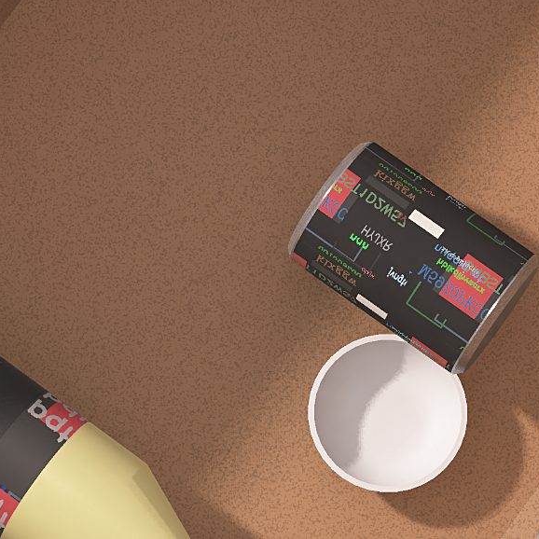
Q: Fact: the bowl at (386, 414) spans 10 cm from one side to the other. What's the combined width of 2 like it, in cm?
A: Going by the figure you gave, it's 20 cm.
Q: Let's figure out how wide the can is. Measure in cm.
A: The width of the can is 9 cm.
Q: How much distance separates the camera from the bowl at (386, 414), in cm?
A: The distance between the lens and the bowl at (386, 414) is 204 cm.
